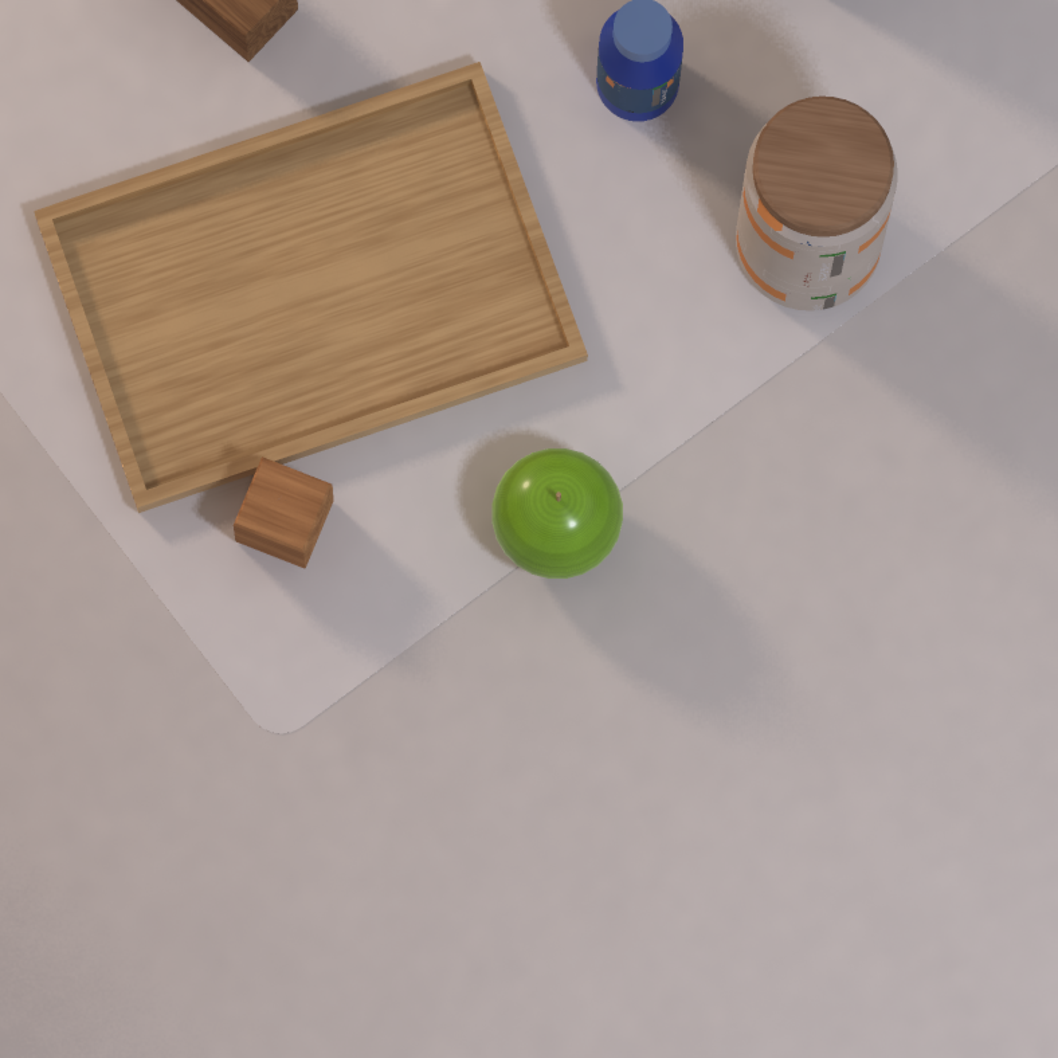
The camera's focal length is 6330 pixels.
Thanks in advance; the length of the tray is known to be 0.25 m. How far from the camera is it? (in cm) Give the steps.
Physical span = 25.0 cm, as given
Endpoints: (86, 362), (533, 210)
Span in pixels = √((533 - 86)² + (362 - 210)²) = 472 px
Distance = focal length × physical span / span in pixels = 6330 × 25.0 / 472 = 335.3 cm
